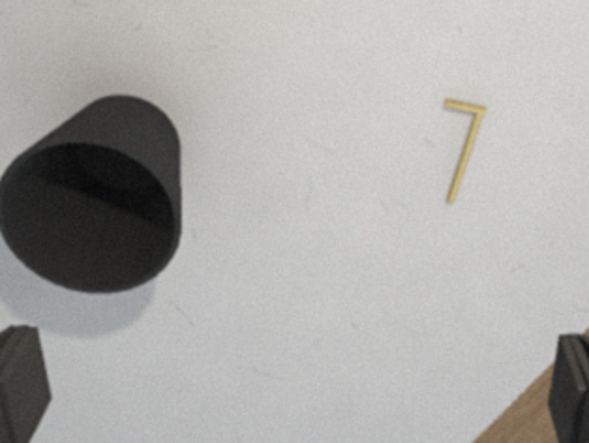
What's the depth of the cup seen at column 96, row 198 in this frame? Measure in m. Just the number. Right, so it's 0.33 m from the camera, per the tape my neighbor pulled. 0.33
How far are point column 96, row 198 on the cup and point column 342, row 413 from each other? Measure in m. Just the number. 0.165
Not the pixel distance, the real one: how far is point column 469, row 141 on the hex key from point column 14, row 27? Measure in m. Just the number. 0.181
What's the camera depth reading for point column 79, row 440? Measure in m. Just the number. 0.415
